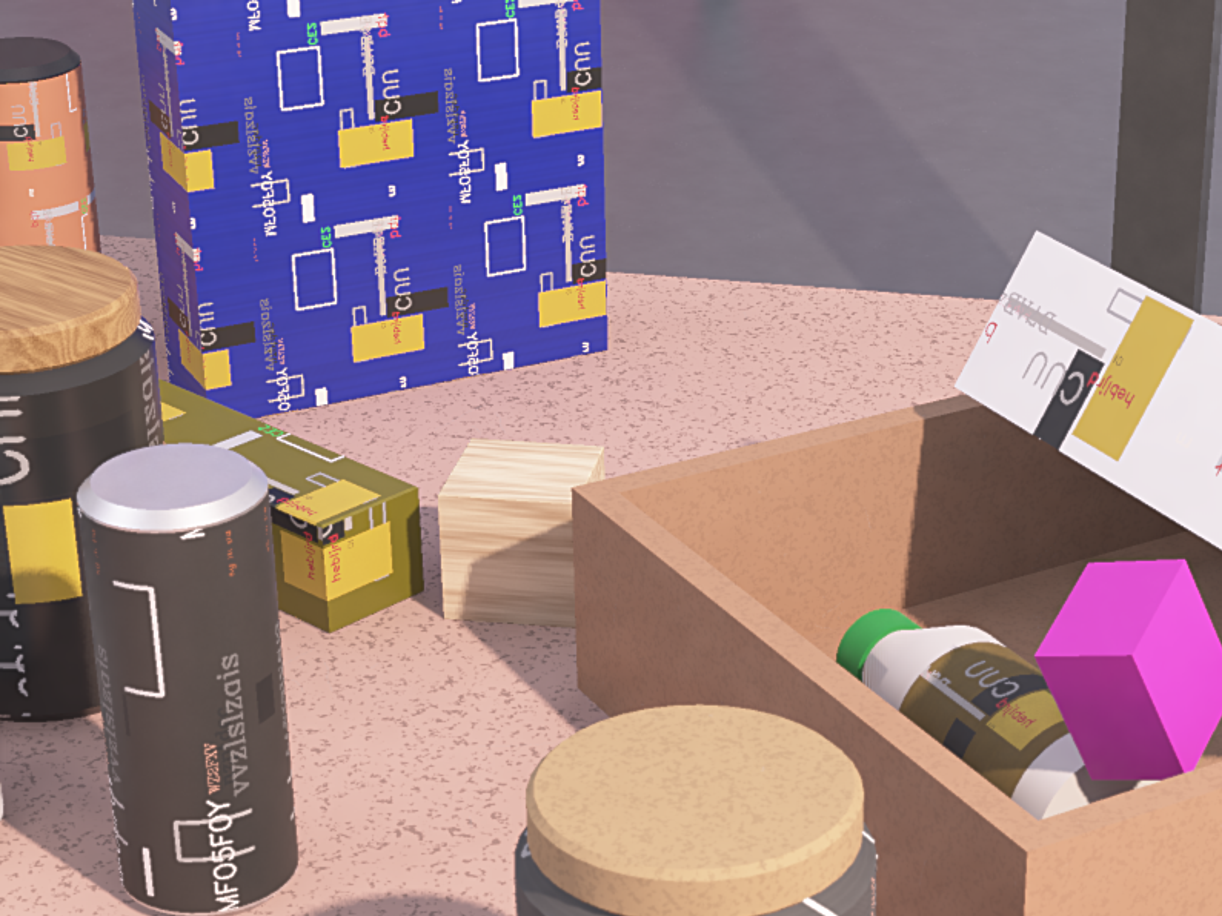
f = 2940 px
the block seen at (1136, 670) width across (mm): 52
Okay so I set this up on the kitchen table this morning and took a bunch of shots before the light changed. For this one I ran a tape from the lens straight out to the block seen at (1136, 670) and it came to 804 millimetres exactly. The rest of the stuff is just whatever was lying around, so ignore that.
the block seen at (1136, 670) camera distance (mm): 804
